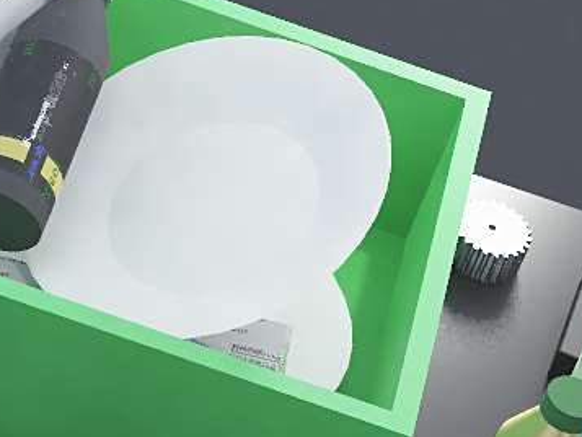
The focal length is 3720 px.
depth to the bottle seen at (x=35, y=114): 2 m
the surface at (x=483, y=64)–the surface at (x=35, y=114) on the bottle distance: 1.9 m
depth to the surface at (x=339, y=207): 2 m
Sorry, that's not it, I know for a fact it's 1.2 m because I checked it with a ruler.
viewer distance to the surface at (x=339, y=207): 1.2 m
